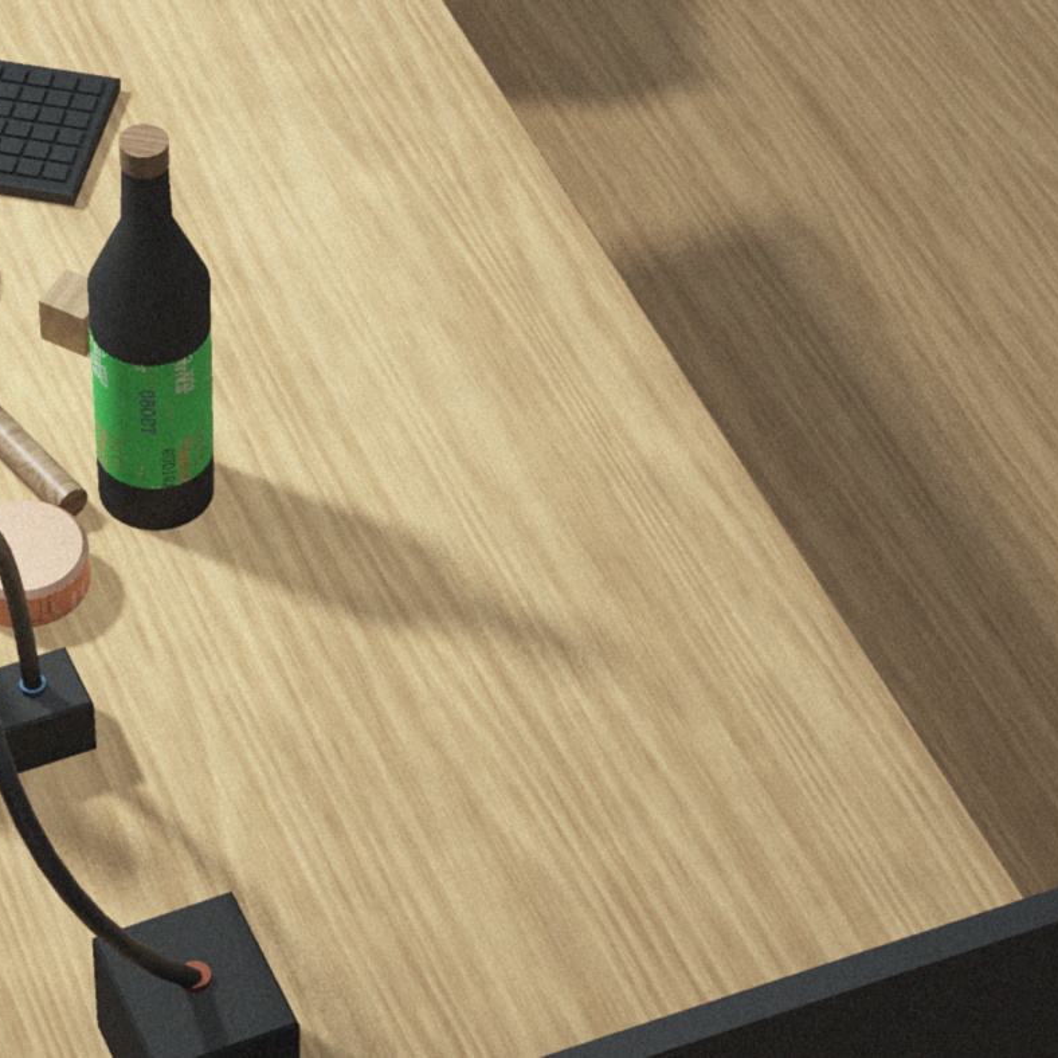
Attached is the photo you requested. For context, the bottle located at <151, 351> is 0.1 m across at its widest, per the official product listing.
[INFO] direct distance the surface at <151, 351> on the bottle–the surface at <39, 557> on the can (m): 0.21
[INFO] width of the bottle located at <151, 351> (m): 0.1
